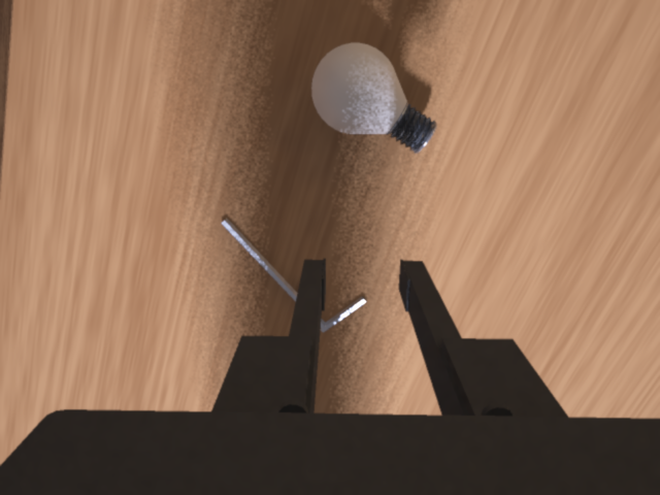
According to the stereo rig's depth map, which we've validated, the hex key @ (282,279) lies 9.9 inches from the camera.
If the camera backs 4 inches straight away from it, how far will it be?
13.9 inches.
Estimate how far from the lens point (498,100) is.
Roughly 8.6 inches.
